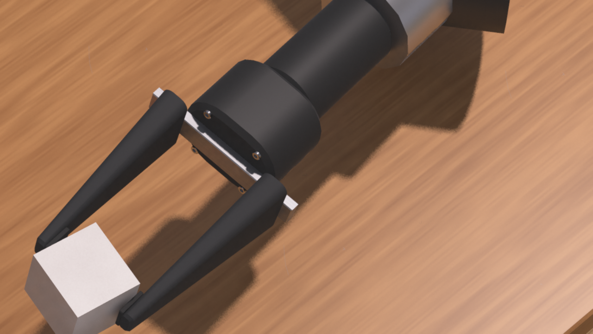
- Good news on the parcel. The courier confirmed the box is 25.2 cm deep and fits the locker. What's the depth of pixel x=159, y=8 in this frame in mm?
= 1411
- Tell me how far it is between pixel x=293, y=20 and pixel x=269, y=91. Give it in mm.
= 187
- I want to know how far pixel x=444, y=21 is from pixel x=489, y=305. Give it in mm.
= 163
